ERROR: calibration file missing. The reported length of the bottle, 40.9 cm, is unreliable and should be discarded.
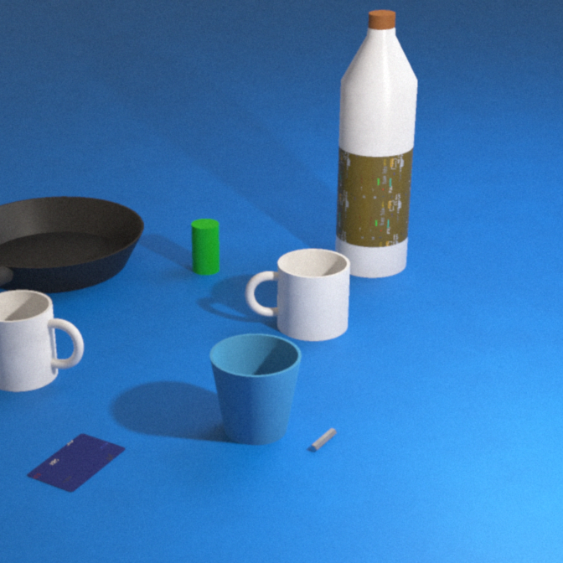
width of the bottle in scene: 8.6 cm.
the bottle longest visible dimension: 31.6 cm.
